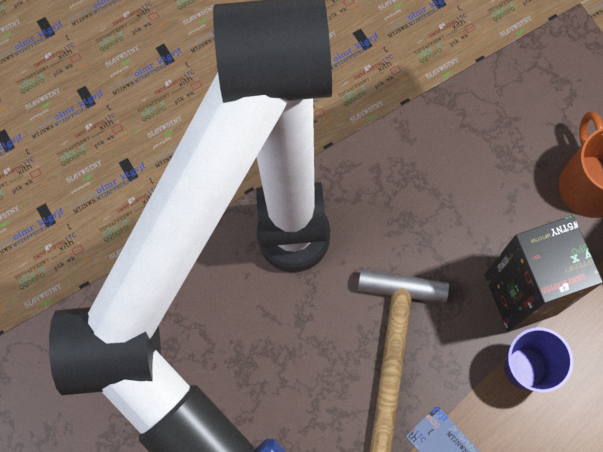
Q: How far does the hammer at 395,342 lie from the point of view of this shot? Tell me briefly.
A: 110.5 centimetres from the camera.
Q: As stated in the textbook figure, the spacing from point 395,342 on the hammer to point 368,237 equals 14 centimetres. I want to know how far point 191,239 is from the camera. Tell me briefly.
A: The camera is 66 centimetres from point 191,239.
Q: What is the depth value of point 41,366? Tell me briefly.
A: It's 110 centimetres away.
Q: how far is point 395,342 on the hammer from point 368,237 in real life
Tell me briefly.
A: It comes to 14 centimetres.
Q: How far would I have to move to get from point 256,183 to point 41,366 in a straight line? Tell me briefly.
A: 86.7 centimetres
